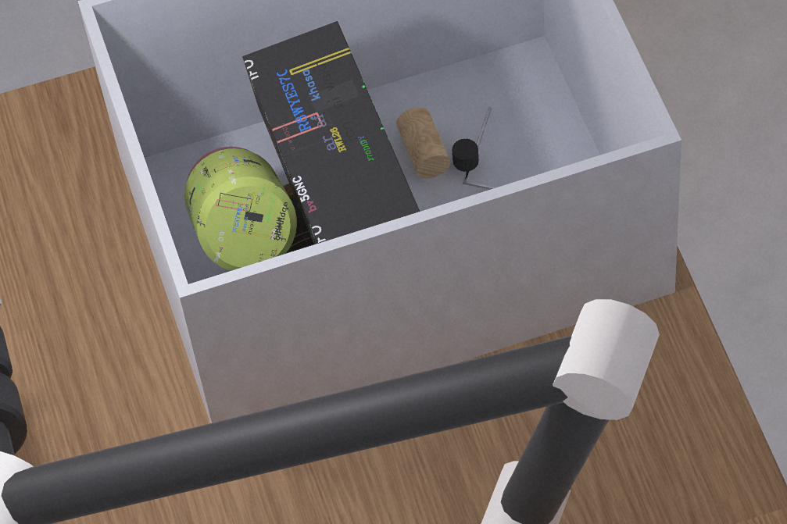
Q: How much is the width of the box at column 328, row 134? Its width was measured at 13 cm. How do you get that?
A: Real size ≈ 13.0 cm (given)
There's nothing to calculate: the width is 13.0 cm.
